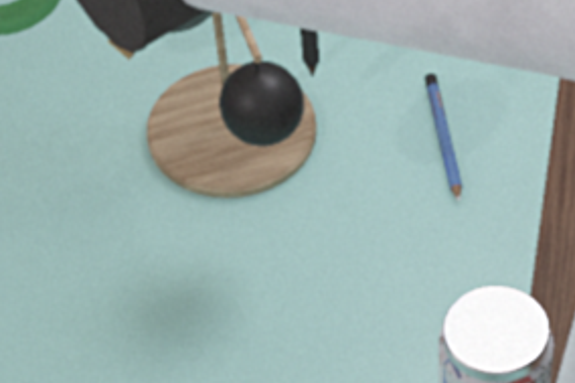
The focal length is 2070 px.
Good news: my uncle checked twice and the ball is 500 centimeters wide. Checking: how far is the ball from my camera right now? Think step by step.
500 centimeters can't be right, so I'll go by the picture.
Actual size ≈ 6.7 cm
Endpoints: (219, 103), (304, 103)
Apparent size = 304 − 219 = 85 px
Distance = focal length × actual size ÷ apparent size = 2070 × 6.7 ÷ 85 = 163.2 cm
